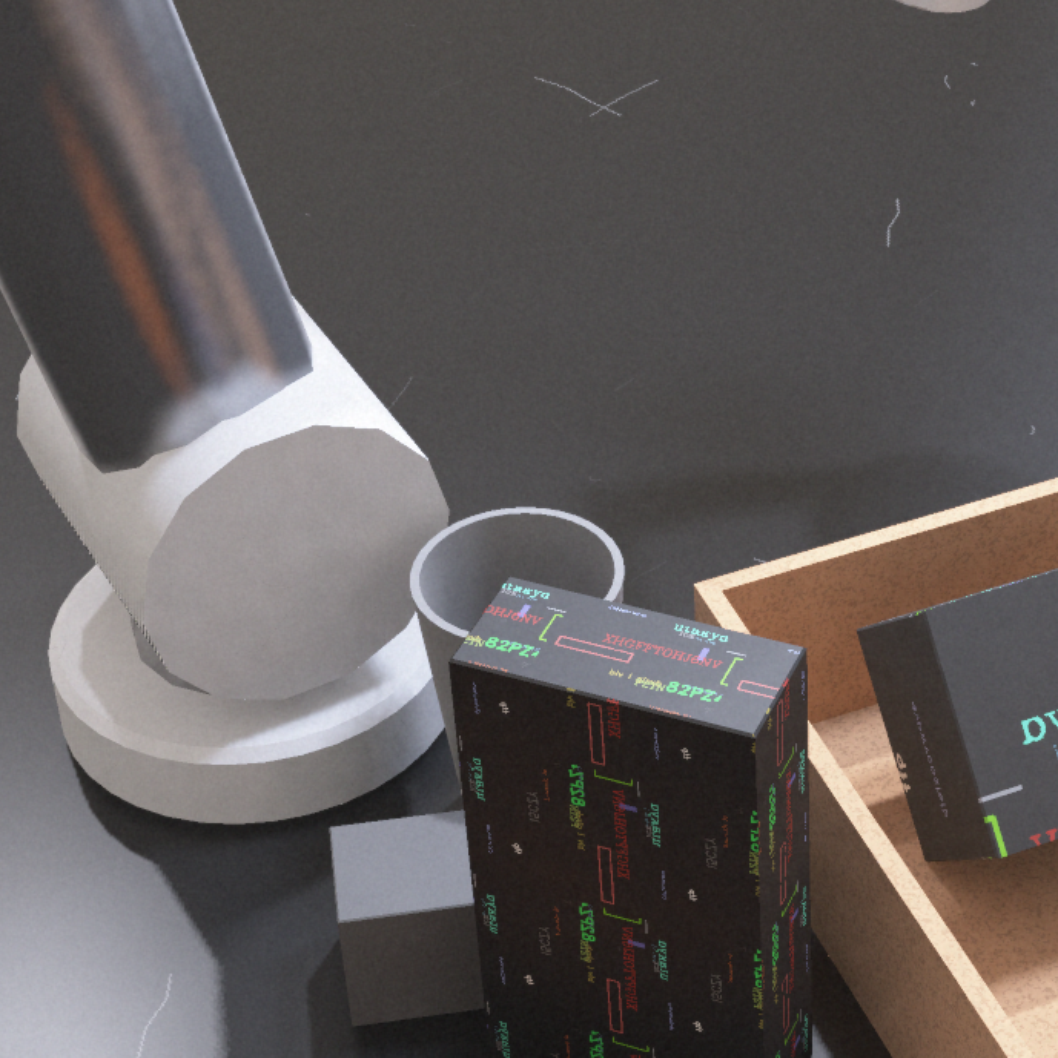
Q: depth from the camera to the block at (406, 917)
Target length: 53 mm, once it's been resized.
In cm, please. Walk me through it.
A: Real span ≈ 6.3 cm
Edges: (395, 819), (417, 1017)
Span in pixels = sqrt((417 - 395)^2 + (1017 - 819)^2) = 199 px
Focal length ≈ 3220 px
Distance = focal length * real span / span in pixels = 3220 * 6.3 / 199 = 101.9 cm
